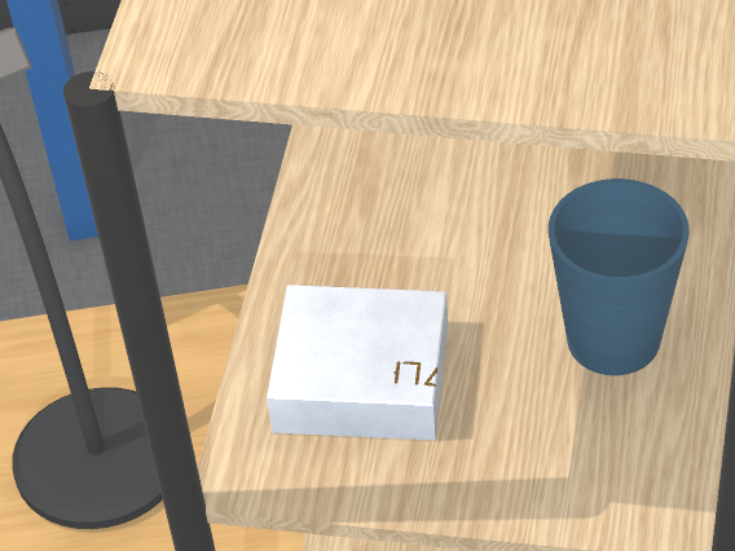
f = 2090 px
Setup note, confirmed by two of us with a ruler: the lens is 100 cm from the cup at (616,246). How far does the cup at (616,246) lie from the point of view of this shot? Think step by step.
Distance from the camera = 100.0 cm (from the question)
No estimate is needed, so the answer is 100.0 cm.
